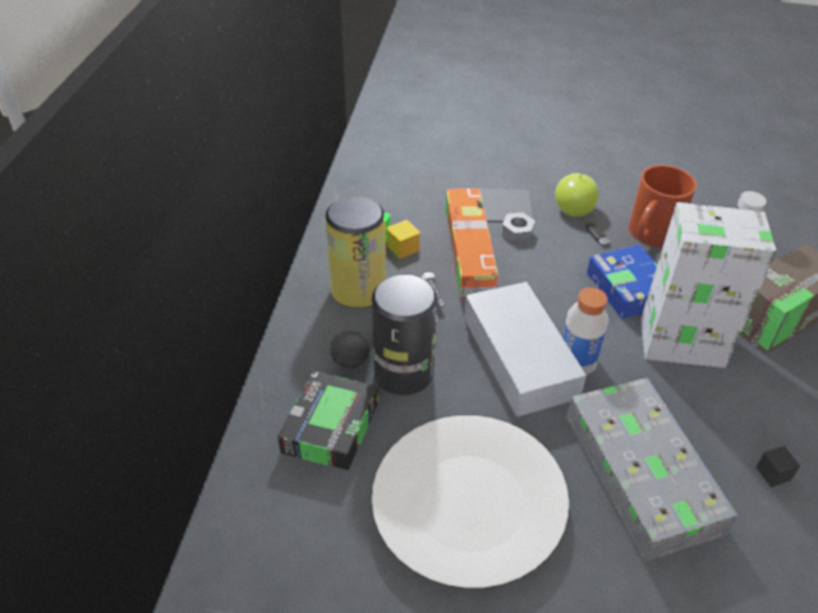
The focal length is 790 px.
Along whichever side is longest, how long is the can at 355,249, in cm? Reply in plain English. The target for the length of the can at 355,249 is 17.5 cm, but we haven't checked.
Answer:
The span of the can at 355,249 along its longest direction is 13 cm.
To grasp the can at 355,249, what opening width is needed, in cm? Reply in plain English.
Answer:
In reality, the can at 355,249 is 6.3 cm wide.
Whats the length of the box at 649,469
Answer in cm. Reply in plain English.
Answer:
The true length of the box at 649,469, not its pixel size, is 17.7 cm.
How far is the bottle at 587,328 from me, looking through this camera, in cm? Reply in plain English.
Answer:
The bottle at 587,328 sits 84.5 cm from the camera.
